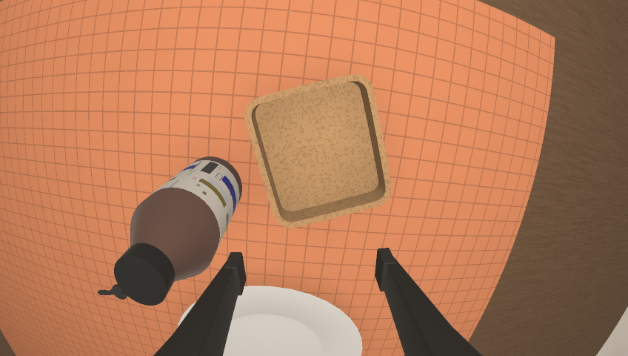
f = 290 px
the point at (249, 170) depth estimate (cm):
25.9
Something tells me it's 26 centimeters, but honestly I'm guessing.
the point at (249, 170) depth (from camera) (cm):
25.9
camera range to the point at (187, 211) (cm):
15.3
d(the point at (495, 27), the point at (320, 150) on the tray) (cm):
22.1
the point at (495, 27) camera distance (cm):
23.2
